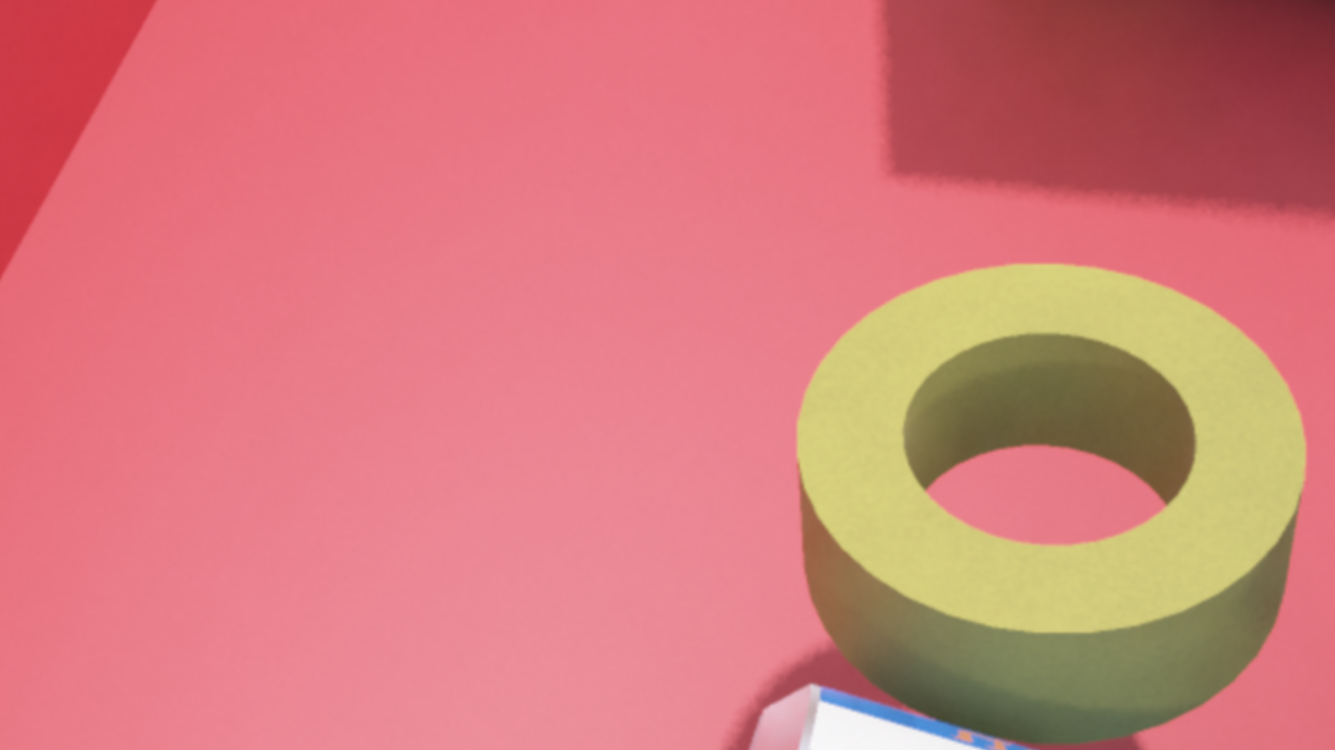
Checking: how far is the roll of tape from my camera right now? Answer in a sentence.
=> The z-distance from the camera to the roll of tape is 9 inches.
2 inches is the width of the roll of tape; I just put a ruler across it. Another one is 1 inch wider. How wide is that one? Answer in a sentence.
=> It works out to 3 inches.
